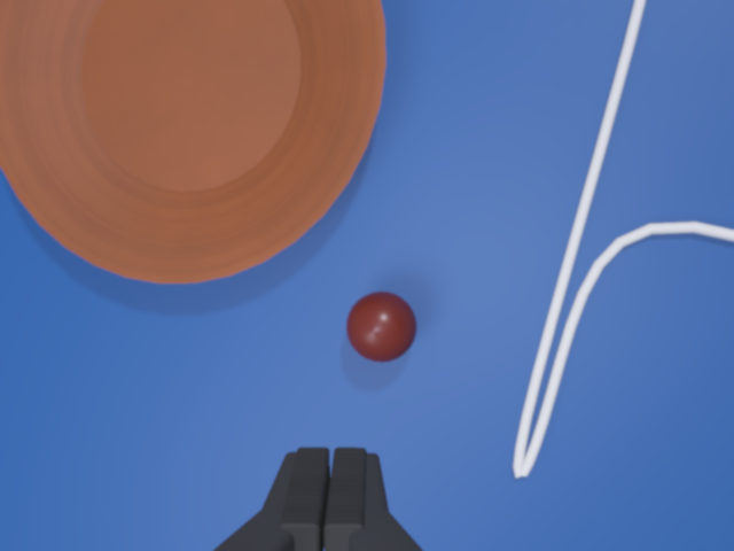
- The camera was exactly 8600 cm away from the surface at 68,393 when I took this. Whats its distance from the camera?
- I think there's been a mix-up: it looks like 33.7 cm, not 8600 cm.
